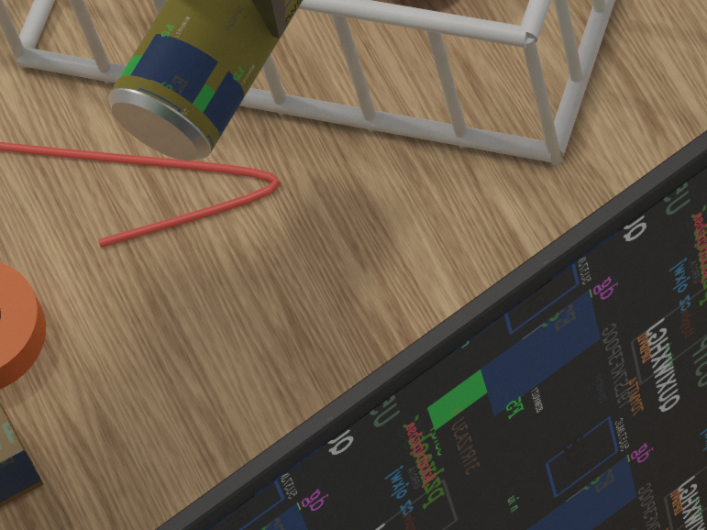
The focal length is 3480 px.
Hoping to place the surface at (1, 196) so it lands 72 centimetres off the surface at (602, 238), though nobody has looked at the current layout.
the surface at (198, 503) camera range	125 centimetres.
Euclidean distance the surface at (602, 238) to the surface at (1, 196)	66 centimetres.
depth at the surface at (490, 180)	183 centimetres.
